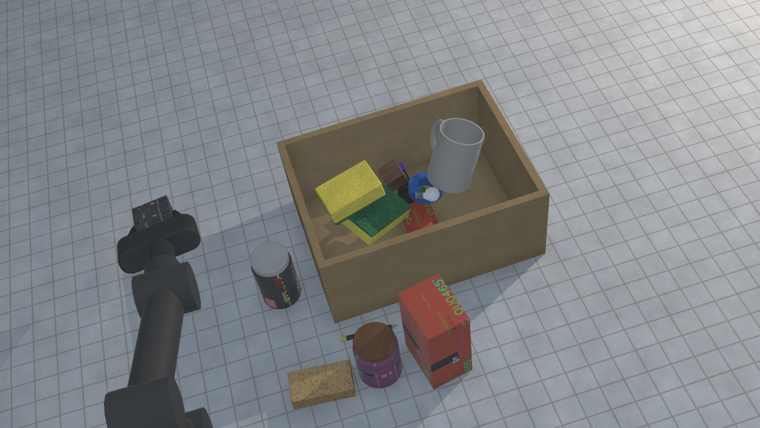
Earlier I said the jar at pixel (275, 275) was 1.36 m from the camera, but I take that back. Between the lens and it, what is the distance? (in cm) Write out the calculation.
Physical size ≈ 6.8 cm
Edge pixels: (256, 281), (294, 269)
Size in pixels = √((294 - 256)² + (281 - 269)²) = 40 px
Focal length ≈ 850 px
Depth = focal length · physical size / size in pixels = 850 · 6.8 / 40 = 144.5 cm
